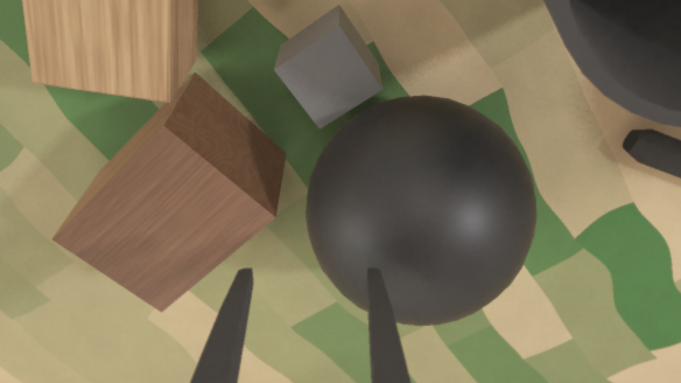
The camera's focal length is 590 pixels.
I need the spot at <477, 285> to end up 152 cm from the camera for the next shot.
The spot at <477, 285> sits 15 cm from the camera.
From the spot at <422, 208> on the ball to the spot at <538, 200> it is 9 cm.
